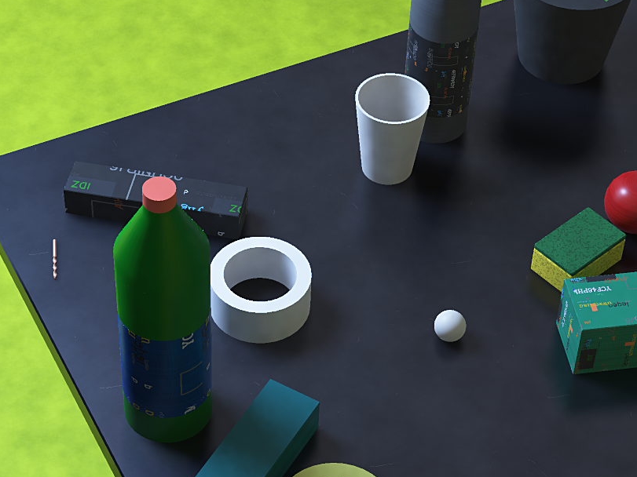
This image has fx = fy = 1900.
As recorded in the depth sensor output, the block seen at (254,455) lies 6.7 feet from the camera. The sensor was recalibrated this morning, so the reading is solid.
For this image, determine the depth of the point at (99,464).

11.1 feet

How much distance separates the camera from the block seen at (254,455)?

6.7 feet

